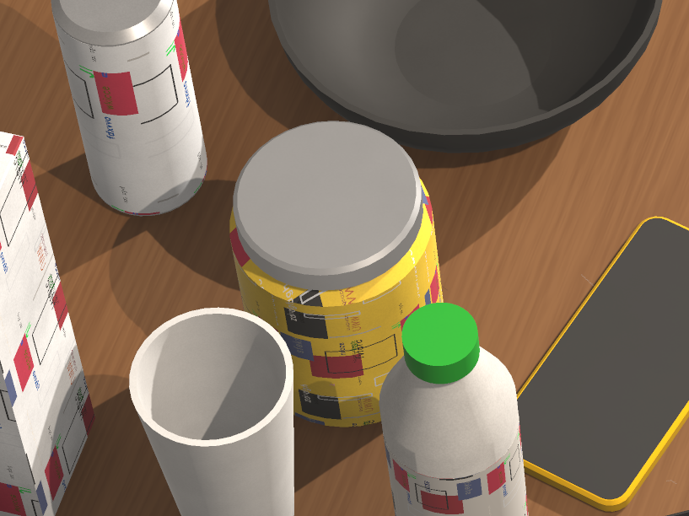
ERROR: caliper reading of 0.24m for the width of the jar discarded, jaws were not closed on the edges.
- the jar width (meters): 0.08
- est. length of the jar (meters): 0.14
